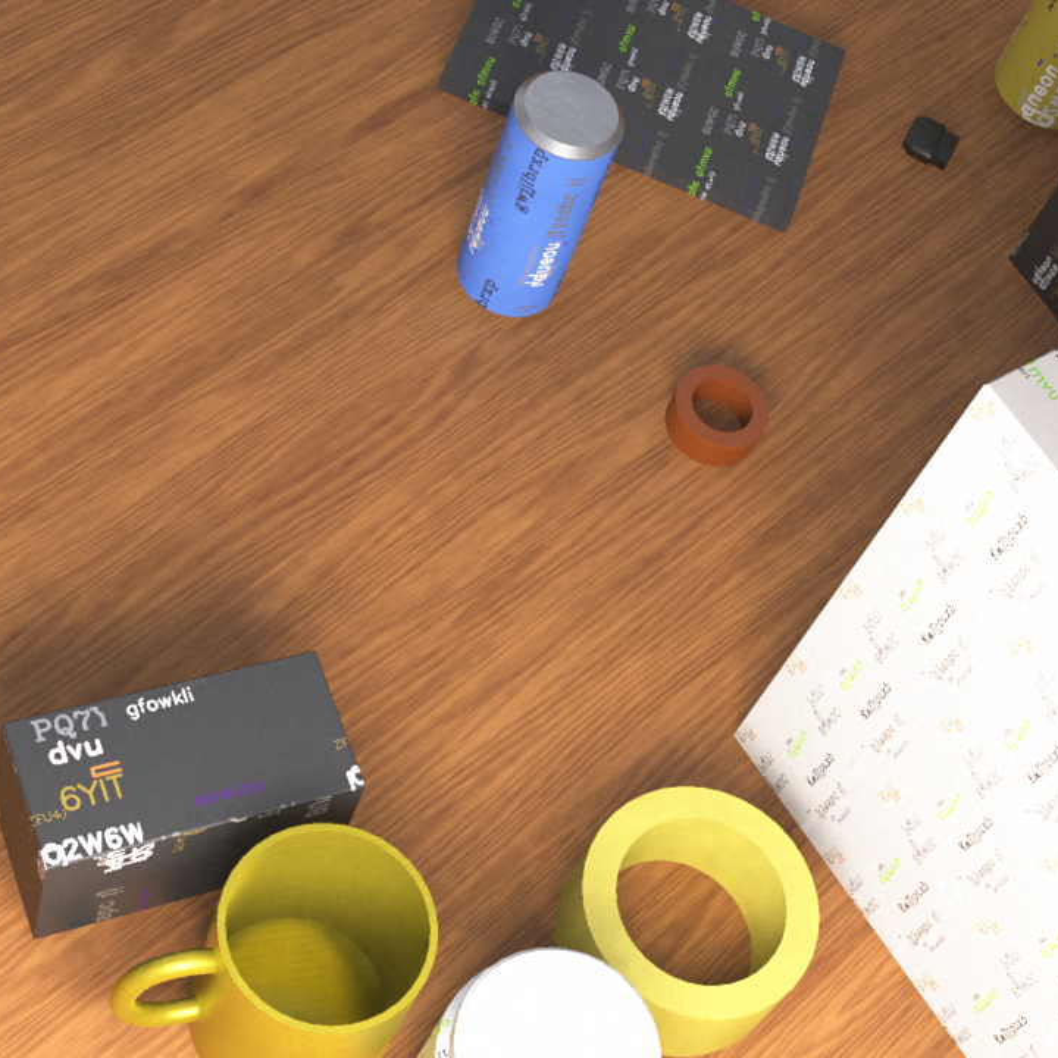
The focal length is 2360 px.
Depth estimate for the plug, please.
approx. 131.7 centimetres
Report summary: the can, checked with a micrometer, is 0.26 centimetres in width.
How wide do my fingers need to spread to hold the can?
About 5.1 centimetres, going by the photo. Is 0.26 centimetres a typo?
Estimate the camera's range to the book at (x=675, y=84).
approx. 128.8 centimetres
